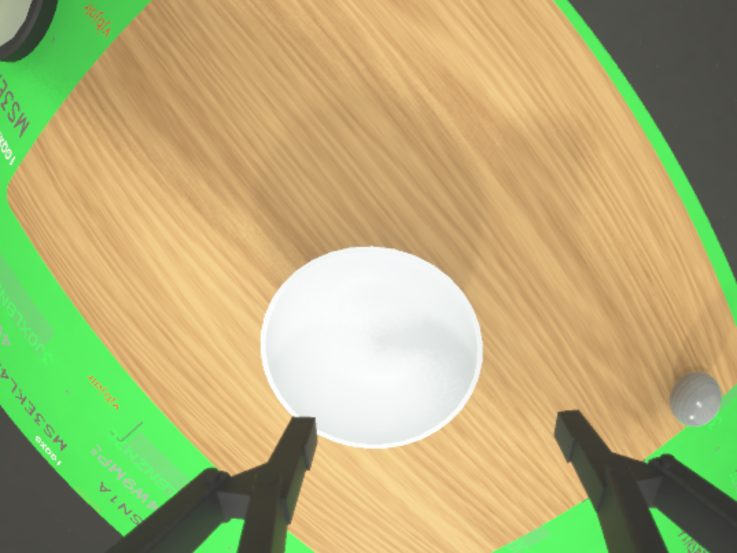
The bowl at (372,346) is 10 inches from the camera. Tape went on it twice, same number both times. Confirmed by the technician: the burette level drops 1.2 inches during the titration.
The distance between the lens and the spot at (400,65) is 9 inches.
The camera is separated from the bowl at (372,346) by 10 inches.
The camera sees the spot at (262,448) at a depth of 11 inches.
